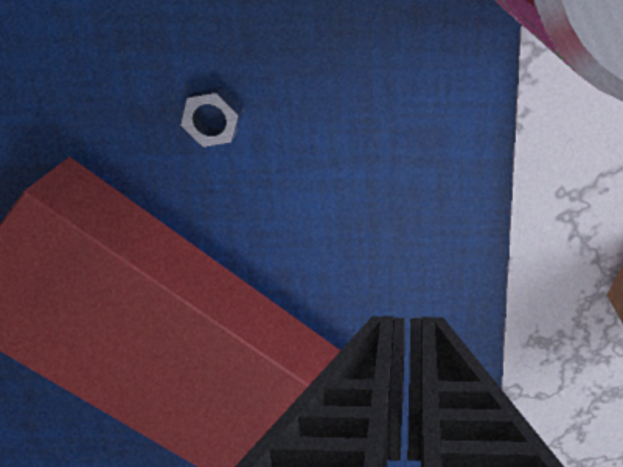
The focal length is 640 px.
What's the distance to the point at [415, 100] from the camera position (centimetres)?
~24.7cm

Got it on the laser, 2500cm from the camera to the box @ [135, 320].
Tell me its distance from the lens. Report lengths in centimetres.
About 26.4cm, going by the photo. Is 2500cm a typo?

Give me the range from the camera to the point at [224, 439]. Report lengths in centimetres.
~28.8cm

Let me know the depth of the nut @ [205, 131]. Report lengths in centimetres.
~25.7cm

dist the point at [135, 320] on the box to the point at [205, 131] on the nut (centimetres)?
~7.8cm

